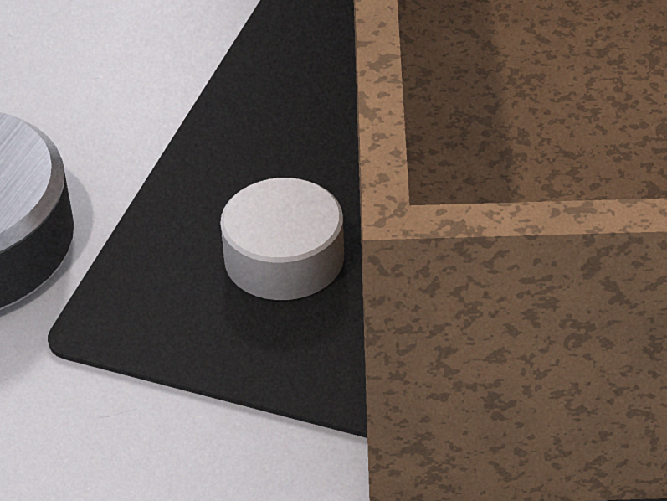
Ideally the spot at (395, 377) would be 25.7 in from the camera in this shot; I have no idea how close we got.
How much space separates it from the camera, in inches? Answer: 20.7 in
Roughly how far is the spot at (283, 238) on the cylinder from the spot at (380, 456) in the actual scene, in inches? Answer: 4.2 in
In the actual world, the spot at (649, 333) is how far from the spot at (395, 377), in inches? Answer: 3 in
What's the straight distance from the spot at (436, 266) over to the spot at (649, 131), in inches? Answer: 8.9 in
